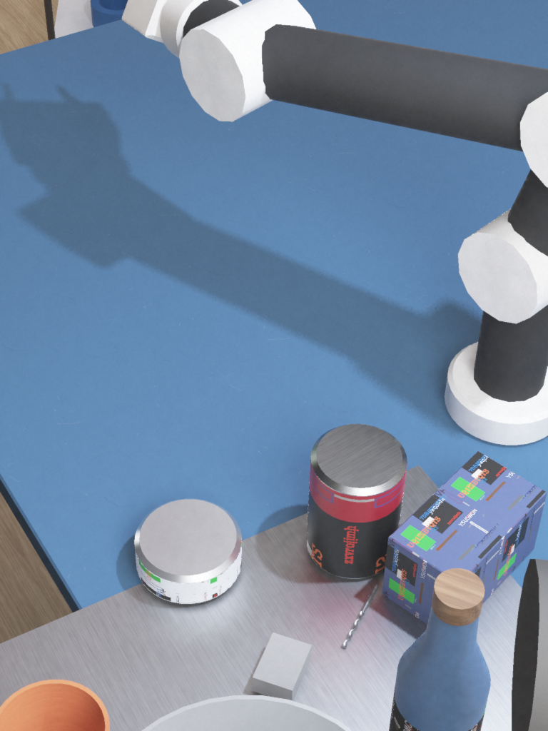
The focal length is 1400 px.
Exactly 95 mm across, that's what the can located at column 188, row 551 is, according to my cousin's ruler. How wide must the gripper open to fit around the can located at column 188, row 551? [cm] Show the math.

Actual span = 9.5 cm (as stated)
No estimate is needed, so the answer is 9.5 cm.
